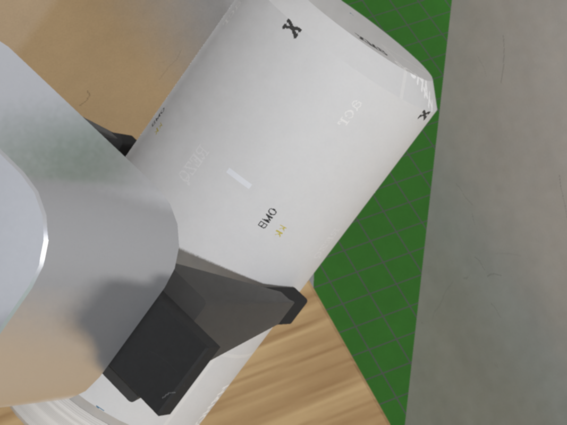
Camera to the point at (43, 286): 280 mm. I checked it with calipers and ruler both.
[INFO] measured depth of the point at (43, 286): 280 mm
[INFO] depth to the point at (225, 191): 387 mm
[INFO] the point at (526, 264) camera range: 737 mm
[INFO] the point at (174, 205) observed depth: 392 mm
